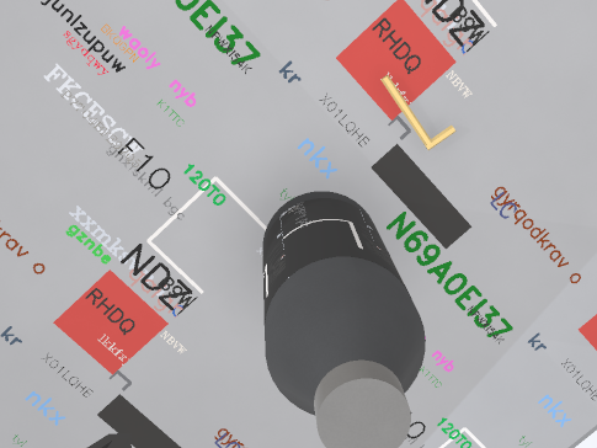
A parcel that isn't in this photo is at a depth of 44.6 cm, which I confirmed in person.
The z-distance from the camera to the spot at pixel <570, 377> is 45.8 cm.
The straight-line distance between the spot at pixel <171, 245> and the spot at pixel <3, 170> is 9.1 cm.
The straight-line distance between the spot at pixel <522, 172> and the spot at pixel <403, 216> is 6.6 cm.
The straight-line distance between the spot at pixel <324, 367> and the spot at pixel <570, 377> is 23.9 cm.
